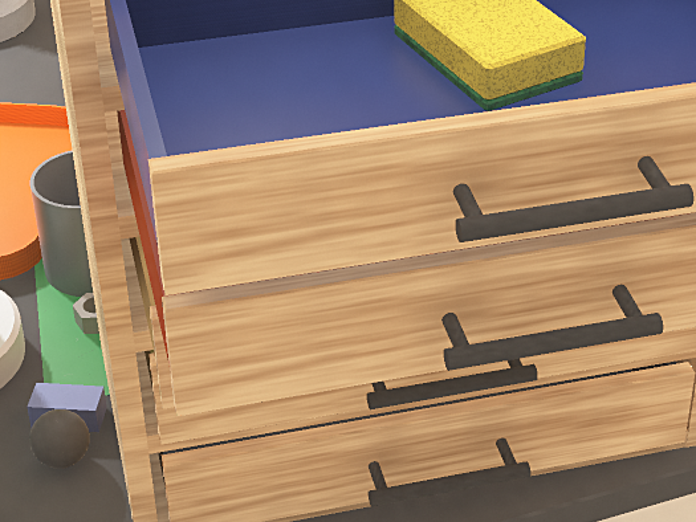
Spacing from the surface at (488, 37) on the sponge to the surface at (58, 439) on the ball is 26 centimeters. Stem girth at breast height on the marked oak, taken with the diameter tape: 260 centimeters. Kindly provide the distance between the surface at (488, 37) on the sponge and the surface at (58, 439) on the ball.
Based on your figure, 26 centimeters.
